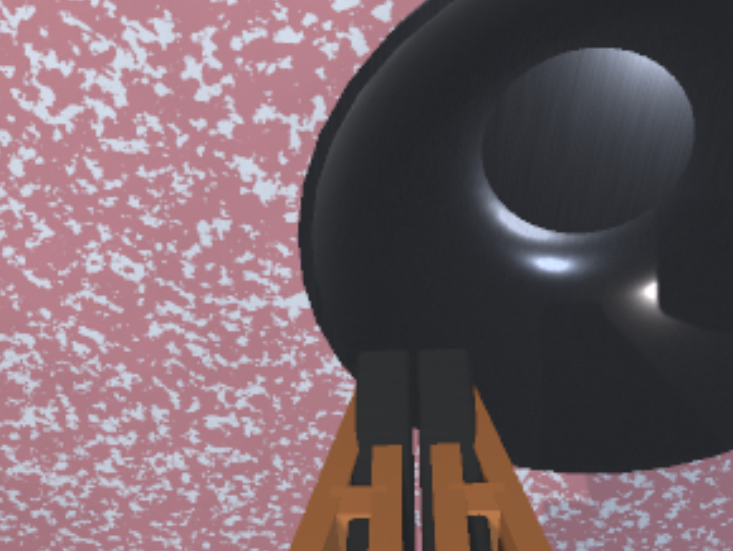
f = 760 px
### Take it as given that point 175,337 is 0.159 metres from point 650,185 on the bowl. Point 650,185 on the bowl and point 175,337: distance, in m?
0.159 metres

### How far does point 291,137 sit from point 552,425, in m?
0.108 metres

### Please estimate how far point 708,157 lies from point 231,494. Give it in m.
0.215 metres

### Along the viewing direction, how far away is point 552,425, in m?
0.217 metres

